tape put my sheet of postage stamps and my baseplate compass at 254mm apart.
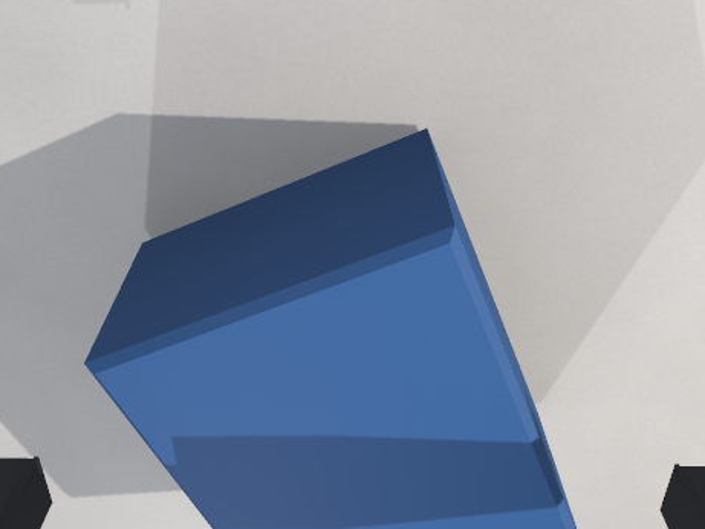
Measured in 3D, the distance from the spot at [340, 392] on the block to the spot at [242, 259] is 25mm.
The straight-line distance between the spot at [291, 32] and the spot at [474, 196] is 43mm.
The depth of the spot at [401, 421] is 109mm.
